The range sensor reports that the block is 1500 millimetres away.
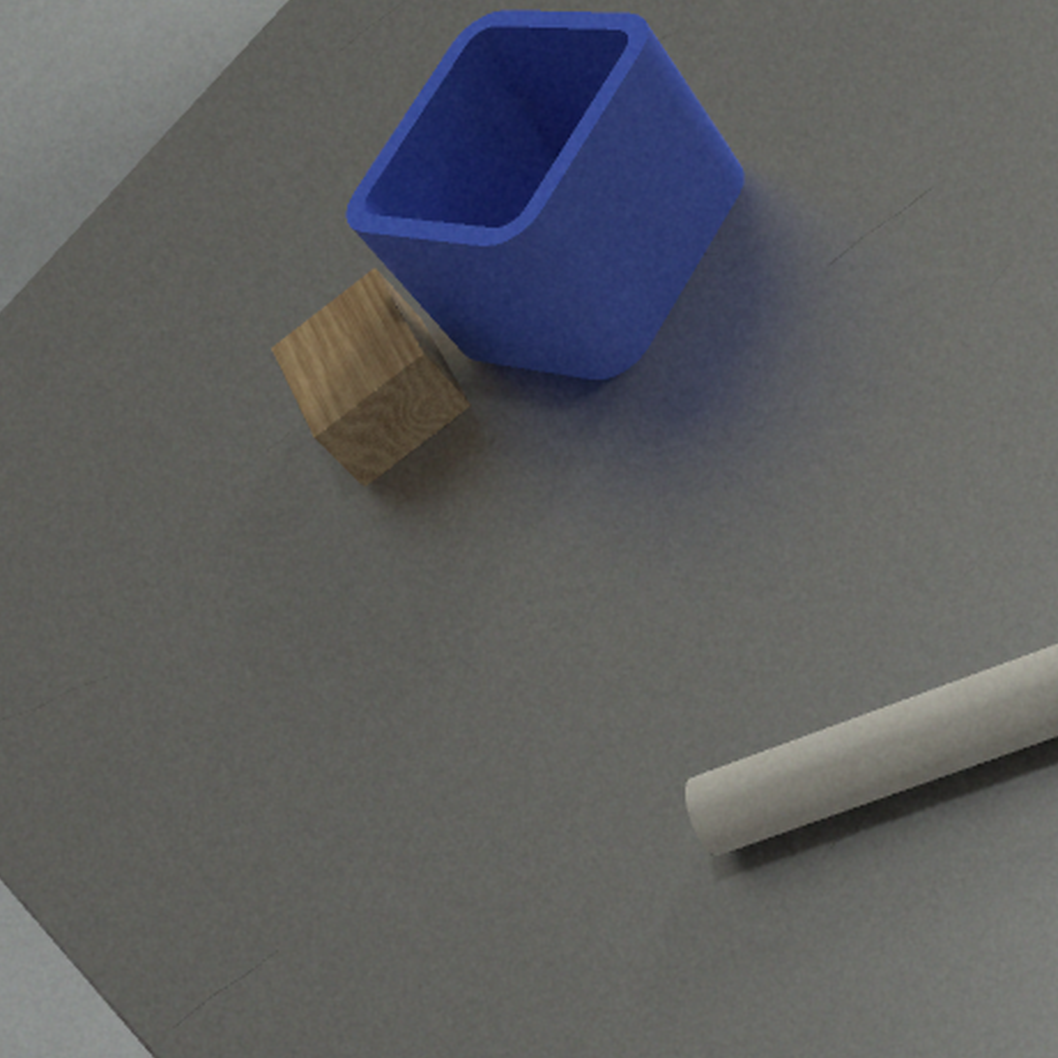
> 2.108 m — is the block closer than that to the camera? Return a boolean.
True
